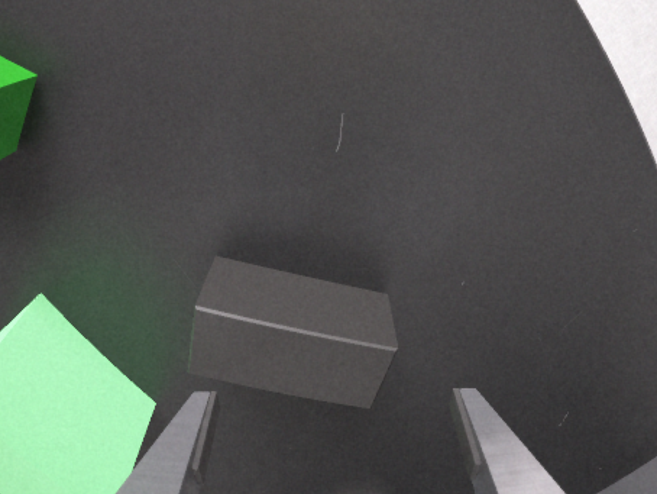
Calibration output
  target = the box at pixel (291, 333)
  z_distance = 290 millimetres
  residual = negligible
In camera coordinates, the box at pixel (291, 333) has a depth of 290 millimetres.
